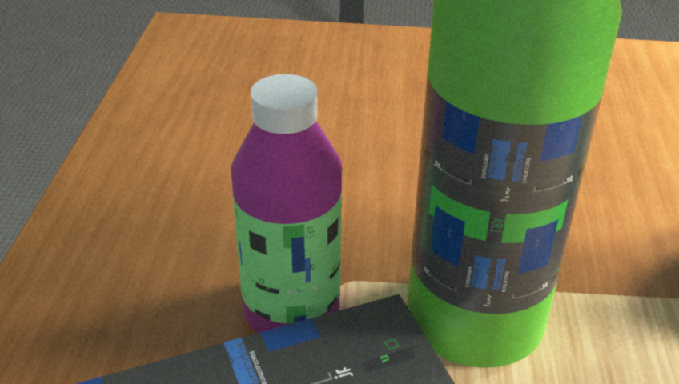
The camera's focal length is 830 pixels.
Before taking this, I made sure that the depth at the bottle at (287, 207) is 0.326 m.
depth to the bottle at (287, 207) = 0.326 m
